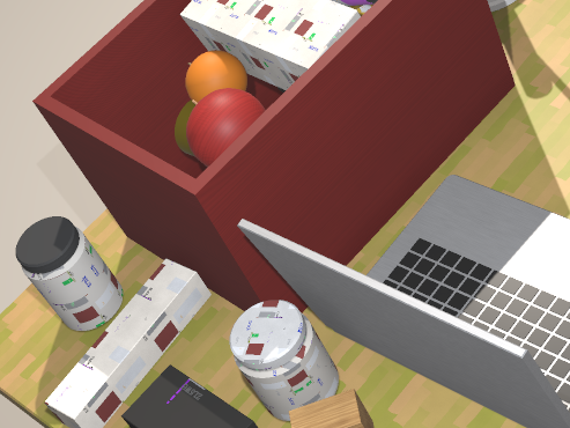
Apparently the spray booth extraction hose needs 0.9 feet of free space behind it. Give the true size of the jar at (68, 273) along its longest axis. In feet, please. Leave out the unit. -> 0.4
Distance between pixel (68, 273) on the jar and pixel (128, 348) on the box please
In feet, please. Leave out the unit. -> 0.3
